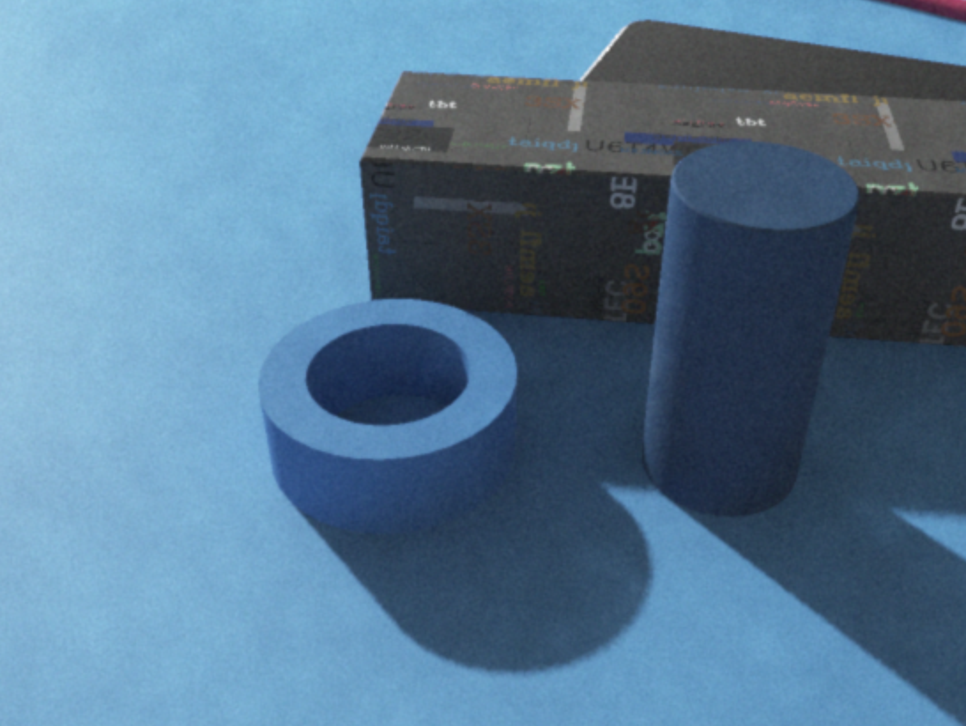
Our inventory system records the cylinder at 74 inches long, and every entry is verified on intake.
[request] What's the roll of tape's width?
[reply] 2 inches
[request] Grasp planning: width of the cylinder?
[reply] 1 inch
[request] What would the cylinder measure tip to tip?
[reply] That 74 inches doesn't fit this picture. I'd estimate 3 inches.
